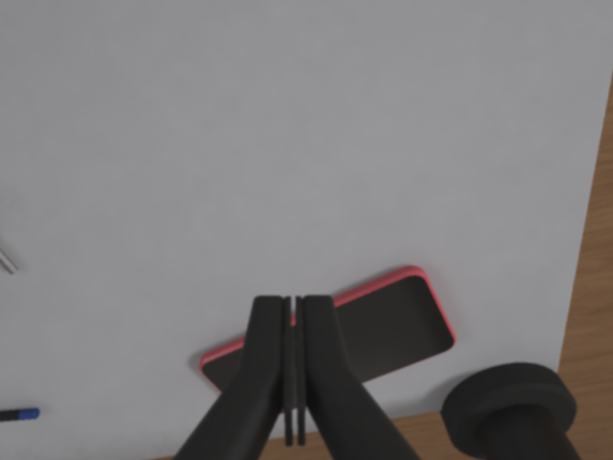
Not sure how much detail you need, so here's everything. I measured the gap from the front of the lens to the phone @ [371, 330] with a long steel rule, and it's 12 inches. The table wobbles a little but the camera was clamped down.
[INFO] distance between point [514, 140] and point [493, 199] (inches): 1.5
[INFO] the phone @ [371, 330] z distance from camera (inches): 12
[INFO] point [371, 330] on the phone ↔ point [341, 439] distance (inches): 8.9
